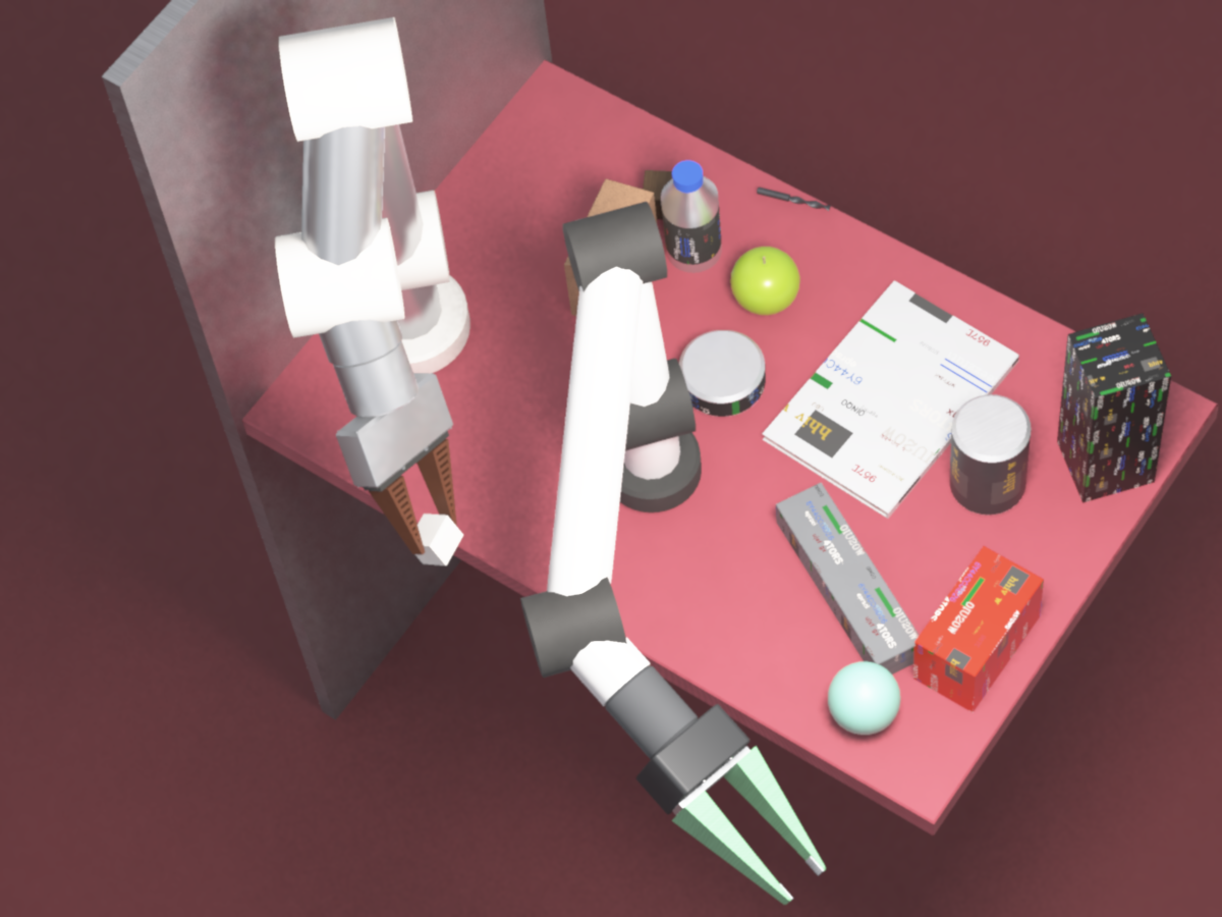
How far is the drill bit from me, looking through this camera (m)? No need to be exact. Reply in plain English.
Approximately 3.2 m.
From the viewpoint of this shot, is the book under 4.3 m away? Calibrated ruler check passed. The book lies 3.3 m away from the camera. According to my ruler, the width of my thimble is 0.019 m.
Yes.
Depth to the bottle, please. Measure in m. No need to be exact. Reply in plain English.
That's 3.3 m.
